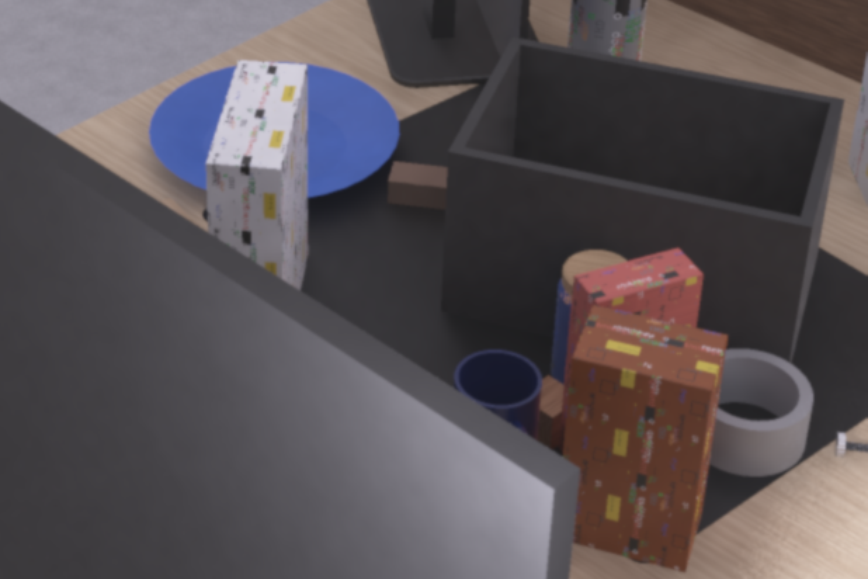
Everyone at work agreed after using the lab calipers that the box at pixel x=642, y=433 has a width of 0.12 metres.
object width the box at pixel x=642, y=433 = 0.12 metres
